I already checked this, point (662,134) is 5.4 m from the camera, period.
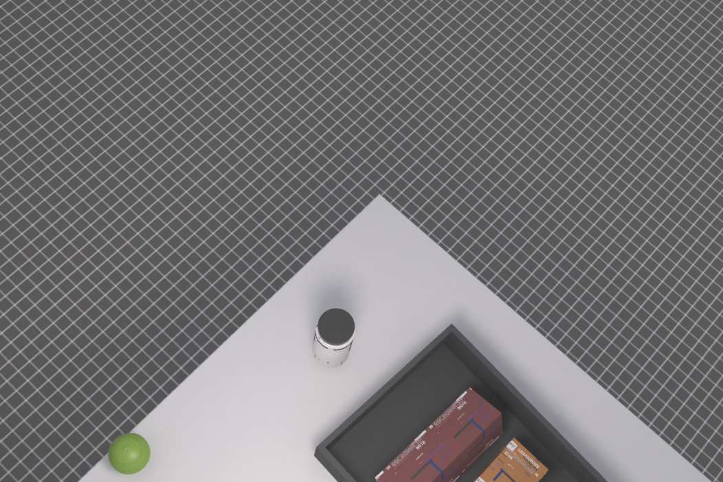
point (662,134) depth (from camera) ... 5.4 m
